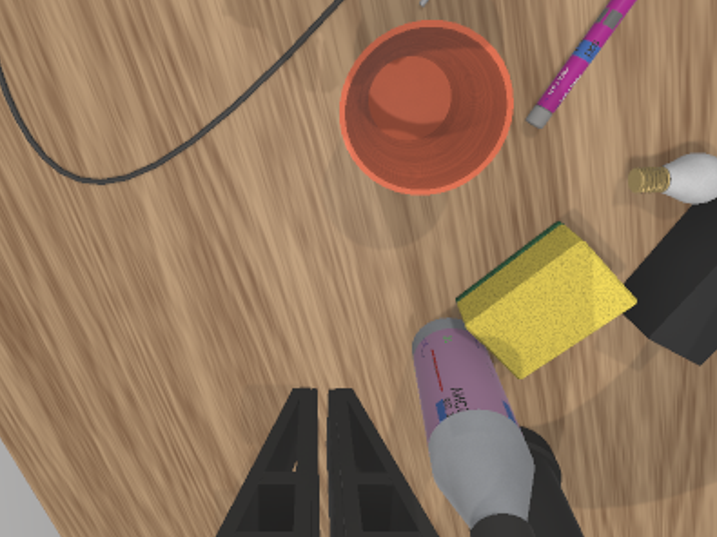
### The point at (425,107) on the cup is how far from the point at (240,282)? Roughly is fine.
8 inches.

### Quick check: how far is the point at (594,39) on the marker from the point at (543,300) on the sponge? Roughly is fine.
7 inches.

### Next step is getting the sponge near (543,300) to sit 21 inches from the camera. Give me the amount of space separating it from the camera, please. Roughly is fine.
12 inches.

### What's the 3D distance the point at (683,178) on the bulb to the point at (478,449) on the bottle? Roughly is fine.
8 inches.

